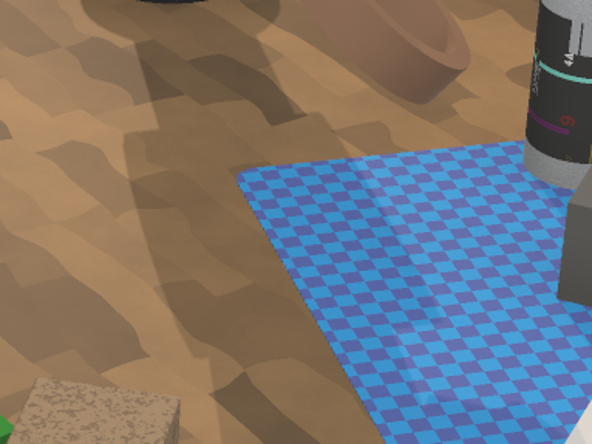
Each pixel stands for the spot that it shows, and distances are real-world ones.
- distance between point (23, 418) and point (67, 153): 0.318 metres
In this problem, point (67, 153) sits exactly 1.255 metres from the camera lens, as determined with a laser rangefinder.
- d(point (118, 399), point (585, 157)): 0.356 metres
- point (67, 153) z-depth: 1.255 metres
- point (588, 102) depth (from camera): 1.225 metres
